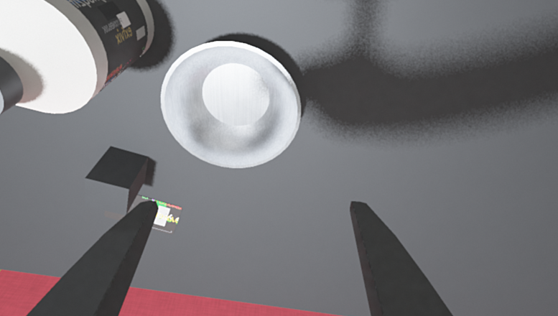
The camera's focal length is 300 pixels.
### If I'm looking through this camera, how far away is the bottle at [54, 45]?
152 mm.

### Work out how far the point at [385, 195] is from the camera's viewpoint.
359 mm.

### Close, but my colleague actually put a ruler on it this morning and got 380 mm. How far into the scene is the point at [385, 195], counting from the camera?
380 mm.

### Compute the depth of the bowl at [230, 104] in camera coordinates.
302 mm.

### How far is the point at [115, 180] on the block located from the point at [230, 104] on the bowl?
137 mm.

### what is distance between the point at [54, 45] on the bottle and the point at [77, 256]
399 mm.

